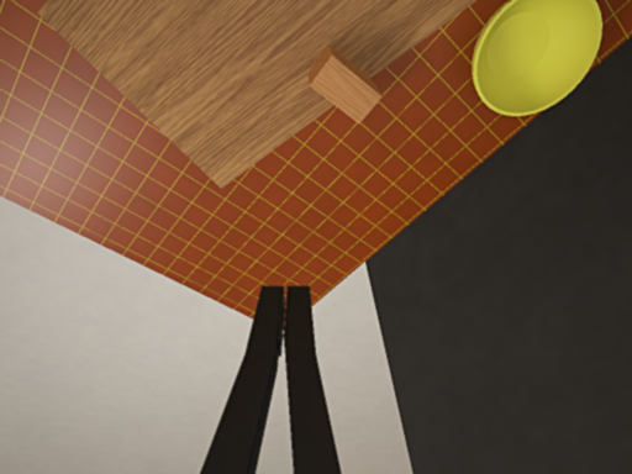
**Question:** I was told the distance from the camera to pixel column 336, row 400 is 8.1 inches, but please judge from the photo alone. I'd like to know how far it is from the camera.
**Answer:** roughly 85.6 inches

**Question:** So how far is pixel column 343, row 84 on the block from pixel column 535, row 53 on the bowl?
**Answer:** roughly 7.6 inches

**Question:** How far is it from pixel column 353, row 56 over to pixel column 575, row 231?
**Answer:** roughly 18.8 inches

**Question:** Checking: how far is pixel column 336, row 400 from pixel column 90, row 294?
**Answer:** roughly 53.1 inches

